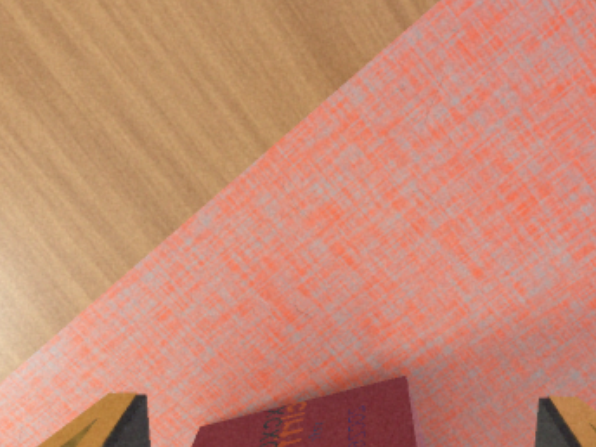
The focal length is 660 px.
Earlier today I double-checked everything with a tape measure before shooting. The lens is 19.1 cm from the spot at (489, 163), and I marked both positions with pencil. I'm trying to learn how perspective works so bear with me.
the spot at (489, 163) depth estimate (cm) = 19.1
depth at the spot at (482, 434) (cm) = 21.3
